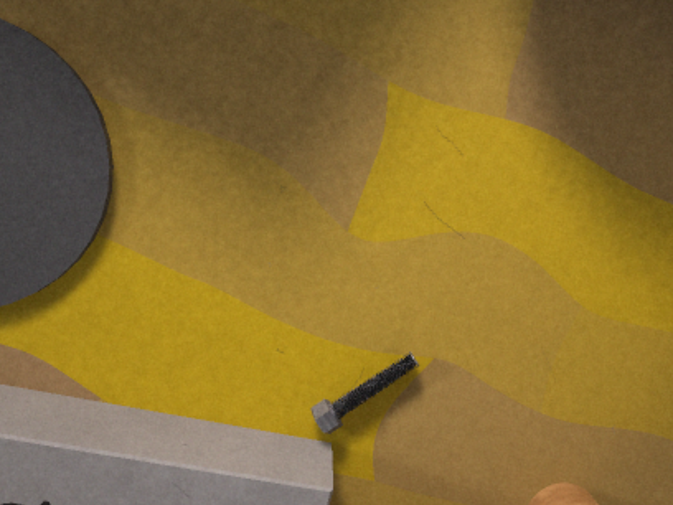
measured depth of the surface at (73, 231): 0.205 m
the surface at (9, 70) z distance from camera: 0.199 m
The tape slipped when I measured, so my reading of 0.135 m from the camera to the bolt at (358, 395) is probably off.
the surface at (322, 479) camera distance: 0.191 m
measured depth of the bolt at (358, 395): 0.21 m
